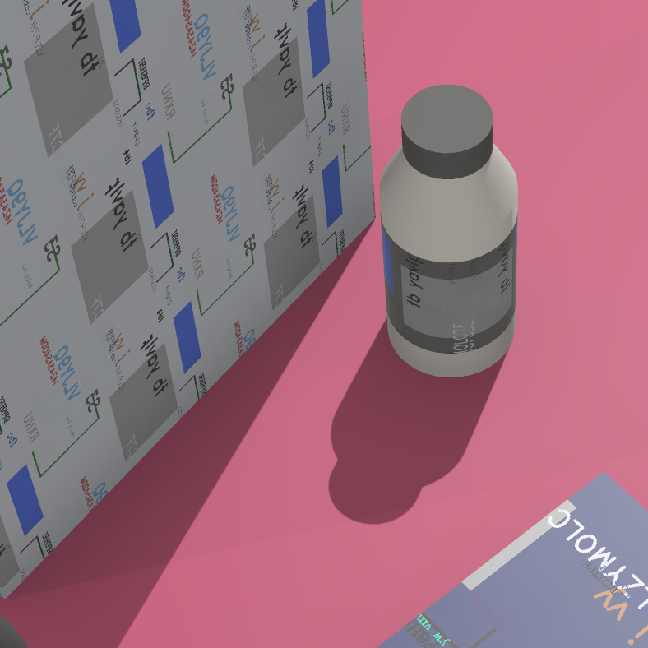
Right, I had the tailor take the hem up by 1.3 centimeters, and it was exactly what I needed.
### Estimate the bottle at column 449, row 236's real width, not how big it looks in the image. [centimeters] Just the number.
4.6

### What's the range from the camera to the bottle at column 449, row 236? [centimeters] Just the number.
69.7

